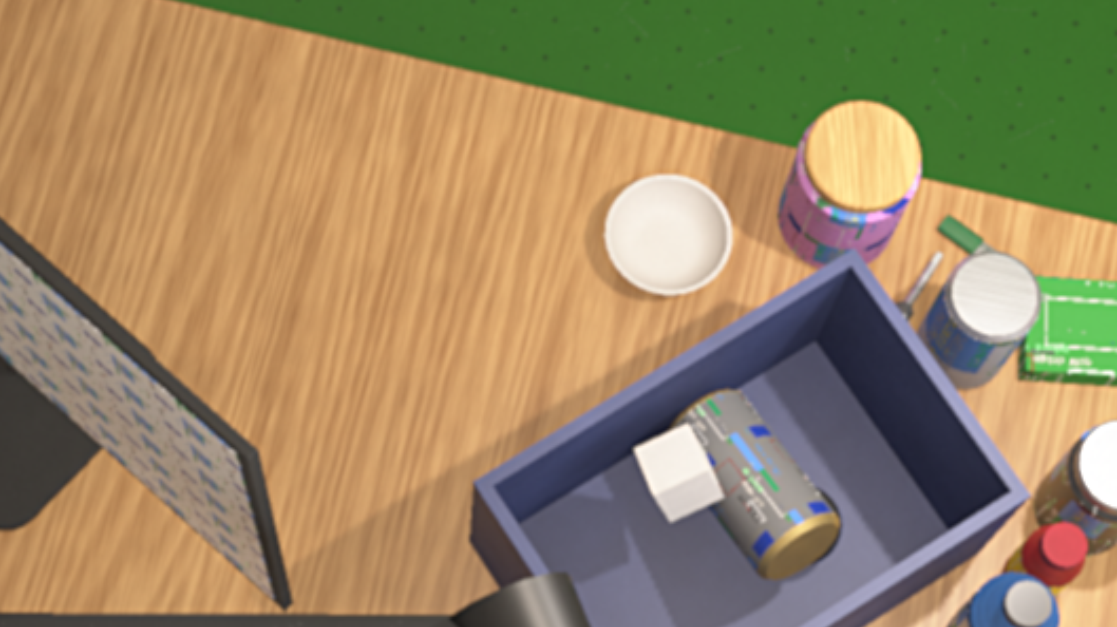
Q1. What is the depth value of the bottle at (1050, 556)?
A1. 5.8 ft, roughly.

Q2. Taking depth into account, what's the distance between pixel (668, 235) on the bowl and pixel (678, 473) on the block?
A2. Looks like 0.8 ft.

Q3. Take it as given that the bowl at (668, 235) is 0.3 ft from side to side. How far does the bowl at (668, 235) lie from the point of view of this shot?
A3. The depth is 6.4 ft.

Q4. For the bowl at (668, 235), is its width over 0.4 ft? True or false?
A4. False.

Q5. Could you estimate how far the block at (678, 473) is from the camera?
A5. Depth: 5.8 ft.

